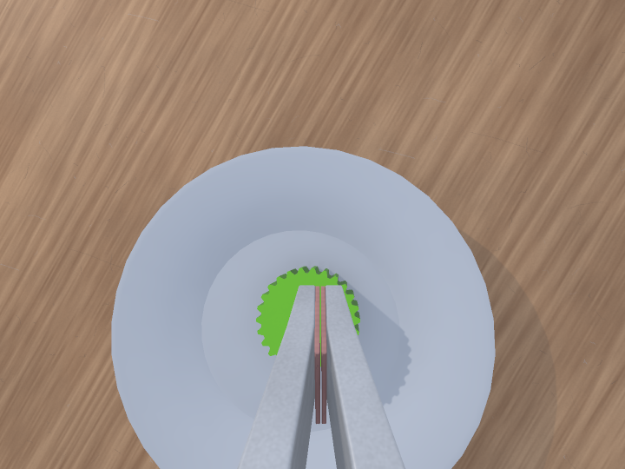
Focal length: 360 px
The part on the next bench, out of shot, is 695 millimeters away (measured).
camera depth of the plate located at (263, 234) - 182 millimeters
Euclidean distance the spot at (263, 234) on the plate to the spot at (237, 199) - 21 millimeters
